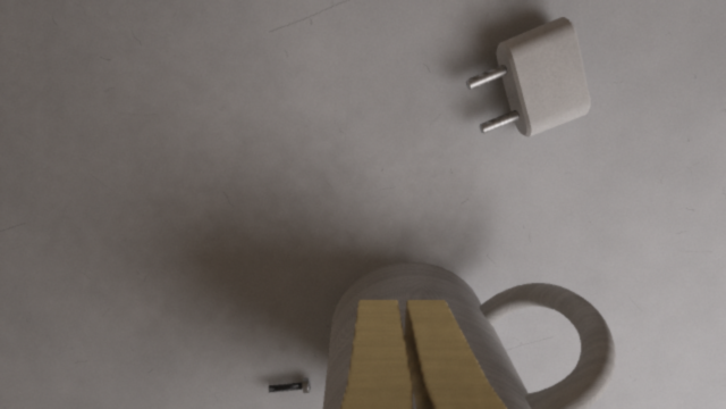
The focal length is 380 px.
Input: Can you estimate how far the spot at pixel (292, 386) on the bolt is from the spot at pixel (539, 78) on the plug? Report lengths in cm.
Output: Approximately 19.1 centimeters
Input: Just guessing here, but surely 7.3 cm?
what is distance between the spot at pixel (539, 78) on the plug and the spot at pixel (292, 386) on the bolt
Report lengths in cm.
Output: Approximately 19.1 centimeters
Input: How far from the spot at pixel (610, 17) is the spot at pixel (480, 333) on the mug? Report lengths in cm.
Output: Approximately 13.6 centimeters
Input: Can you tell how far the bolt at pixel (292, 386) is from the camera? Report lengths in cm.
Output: Approximately 20.7 centimeters
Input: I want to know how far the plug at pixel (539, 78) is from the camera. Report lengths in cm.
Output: Approximately 14.6 centimeters
